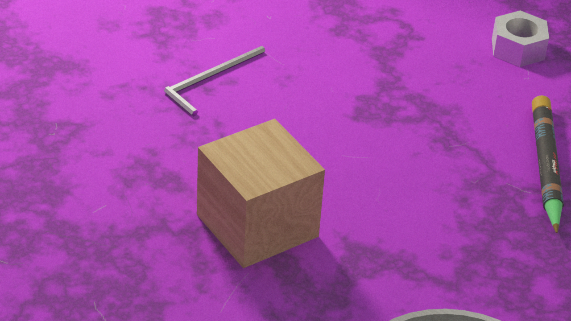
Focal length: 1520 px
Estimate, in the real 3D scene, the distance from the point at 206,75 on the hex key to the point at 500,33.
184 mm.

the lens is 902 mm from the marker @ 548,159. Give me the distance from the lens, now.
902 mm.

